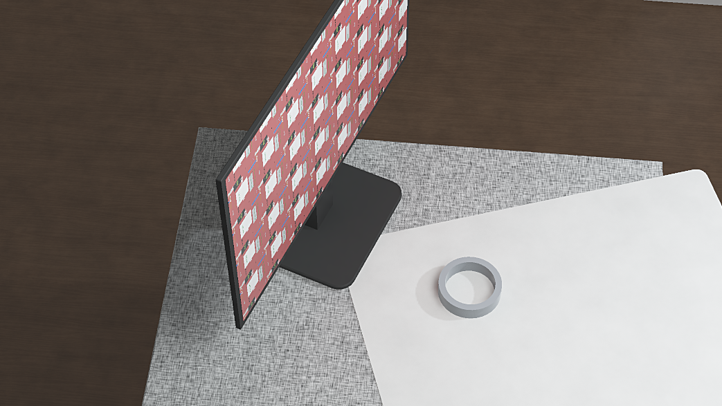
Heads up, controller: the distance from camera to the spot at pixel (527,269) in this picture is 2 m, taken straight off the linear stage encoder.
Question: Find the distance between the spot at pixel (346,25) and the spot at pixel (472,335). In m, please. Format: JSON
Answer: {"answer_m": 0.43}

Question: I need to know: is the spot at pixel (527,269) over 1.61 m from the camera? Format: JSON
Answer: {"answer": true}

